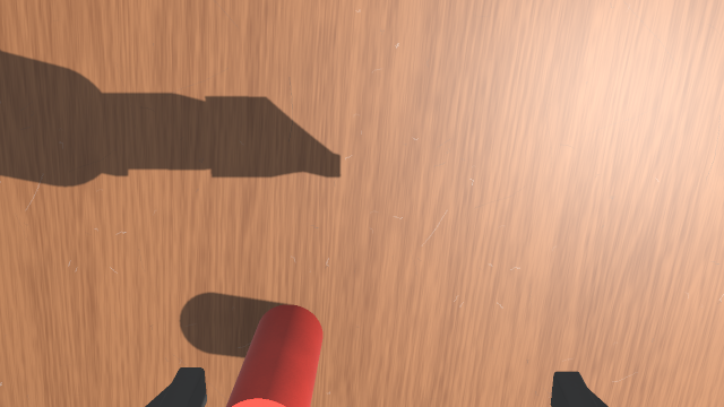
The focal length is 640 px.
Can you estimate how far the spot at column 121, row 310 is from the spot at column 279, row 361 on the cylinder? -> Somewhere around 4 inches.
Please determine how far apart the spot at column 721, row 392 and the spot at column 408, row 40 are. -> Roughly 10 inches in a straight line.
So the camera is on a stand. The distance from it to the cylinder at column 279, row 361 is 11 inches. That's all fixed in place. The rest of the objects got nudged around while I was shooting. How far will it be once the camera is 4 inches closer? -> That would be 7 inches.
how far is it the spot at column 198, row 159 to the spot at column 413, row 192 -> Straight line: 4 inches.
